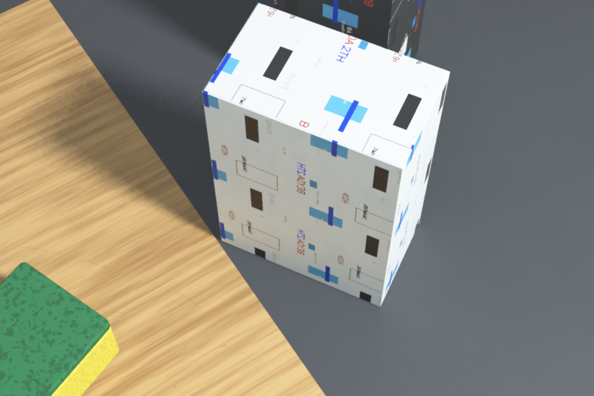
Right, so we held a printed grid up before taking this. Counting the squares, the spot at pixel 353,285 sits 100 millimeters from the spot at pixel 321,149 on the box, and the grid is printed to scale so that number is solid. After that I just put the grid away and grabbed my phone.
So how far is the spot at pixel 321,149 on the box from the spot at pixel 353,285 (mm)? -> 100 millimeters.
